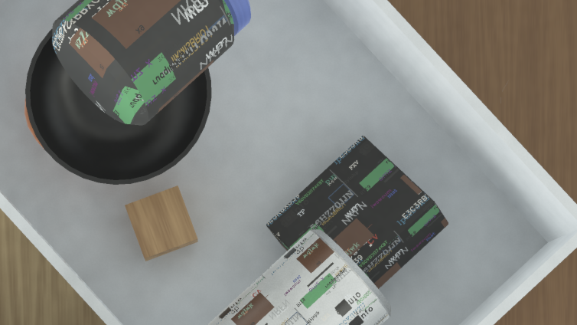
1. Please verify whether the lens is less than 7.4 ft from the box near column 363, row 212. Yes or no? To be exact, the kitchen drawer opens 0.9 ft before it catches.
yes
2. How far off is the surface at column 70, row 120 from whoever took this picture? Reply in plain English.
5.6 ft from the camera.
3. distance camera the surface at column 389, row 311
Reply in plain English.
Around 5.5 ft.
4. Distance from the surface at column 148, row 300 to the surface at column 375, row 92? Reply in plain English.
I'd say 0.7 ft.
